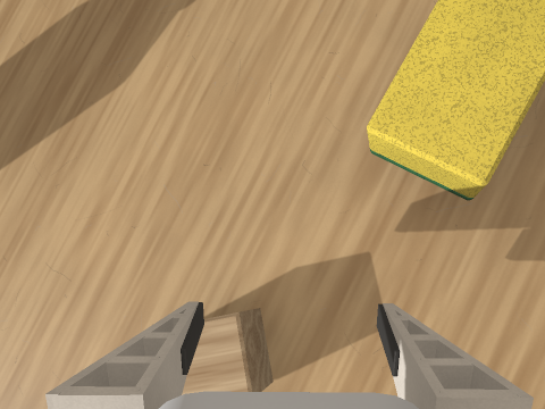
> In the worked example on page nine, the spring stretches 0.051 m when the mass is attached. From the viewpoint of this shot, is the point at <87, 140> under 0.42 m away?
yes
